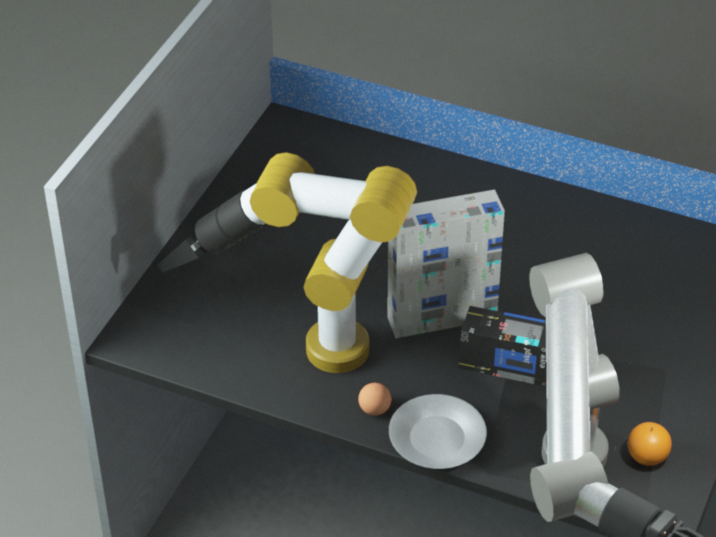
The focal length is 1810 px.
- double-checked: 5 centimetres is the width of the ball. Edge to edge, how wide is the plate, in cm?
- Approx. 15 centimetres.
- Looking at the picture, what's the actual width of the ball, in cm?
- 5 centimetres.
